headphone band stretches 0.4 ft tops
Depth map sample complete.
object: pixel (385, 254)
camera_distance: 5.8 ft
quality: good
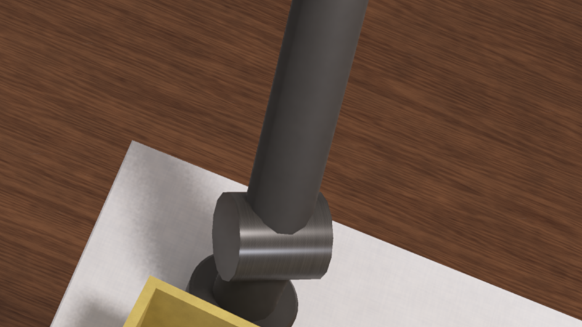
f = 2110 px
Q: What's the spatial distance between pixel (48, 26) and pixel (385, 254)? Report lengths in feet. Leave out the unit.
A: 3.4
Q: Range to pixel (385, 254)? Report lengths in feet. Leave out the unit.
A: 5.8
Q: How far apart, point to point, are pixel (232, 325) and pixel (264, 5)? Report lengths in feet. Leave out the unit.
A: 4.2
